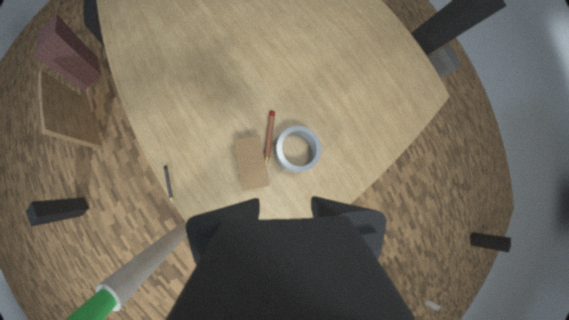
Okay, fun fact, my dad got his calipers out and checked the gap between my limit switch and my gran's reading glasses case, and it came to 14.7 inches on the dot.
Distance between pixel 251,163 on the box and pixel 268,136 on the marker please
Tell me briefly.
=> 3.1 inches
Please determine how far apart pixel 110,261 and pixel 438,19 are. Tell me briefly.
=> 118.8 inches
